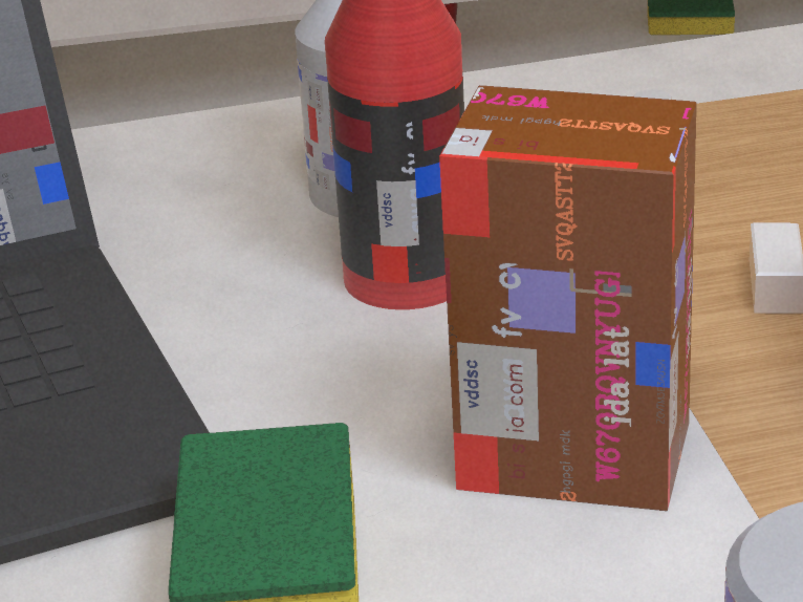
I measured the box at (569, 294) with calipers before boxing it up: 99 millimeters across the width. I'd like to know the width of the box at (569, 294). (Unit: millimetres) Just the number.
99

